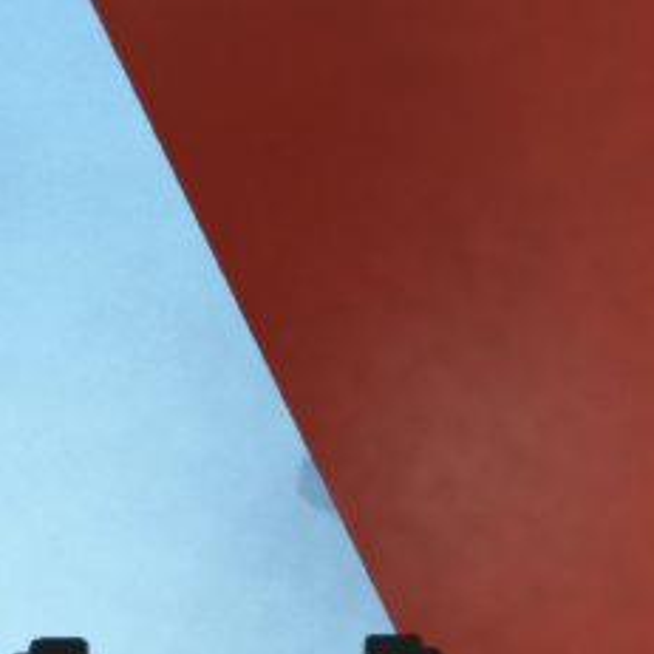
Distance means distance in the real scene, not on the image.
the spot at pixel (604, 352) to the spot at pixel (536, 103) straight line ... 197 mm
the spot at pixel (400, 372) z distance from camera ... 1122 mm
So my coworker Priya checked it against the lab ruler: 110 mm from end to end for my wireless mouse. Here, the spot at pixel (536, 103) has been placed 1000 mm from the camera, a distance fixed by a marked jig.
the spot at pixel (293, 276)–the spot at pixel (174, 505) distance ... 839 mm
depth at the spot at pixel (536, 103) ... 1000 mm
